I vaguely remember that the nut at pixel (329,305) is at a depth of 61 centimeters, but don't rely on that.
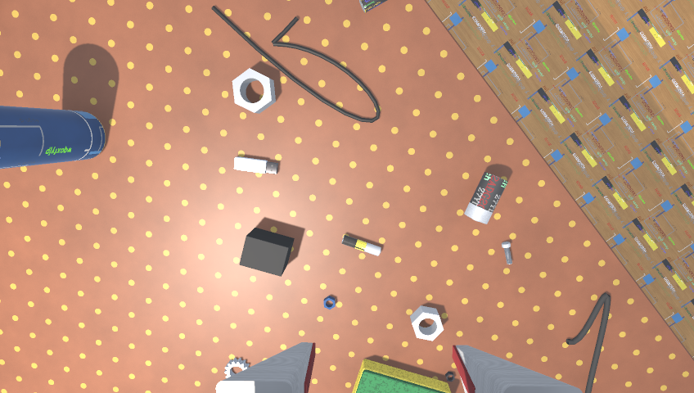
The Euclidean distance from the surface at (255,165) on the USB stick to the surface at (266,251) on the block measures 9 centimeters.
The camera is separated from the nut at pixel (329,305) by 45 centimeters.
